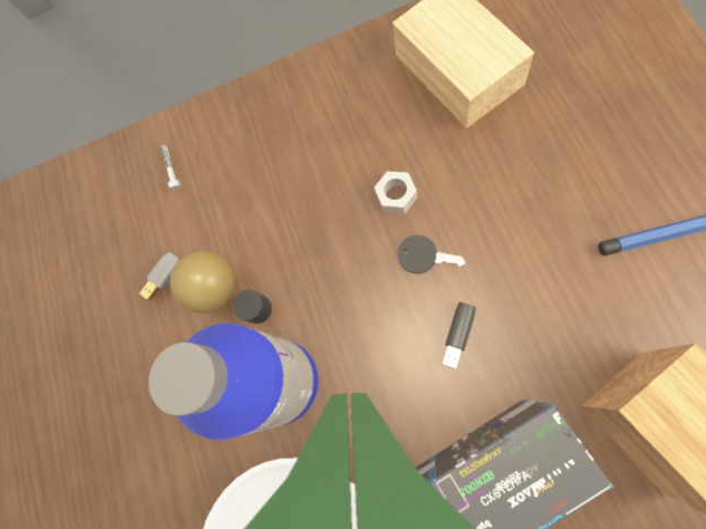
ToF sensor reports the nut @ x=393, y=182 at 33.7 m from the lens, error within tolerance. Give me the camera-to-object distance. About 33.7cm, going by the photo. Is 33.7 m a typo?
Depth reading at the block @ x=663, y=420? about 22.5cm
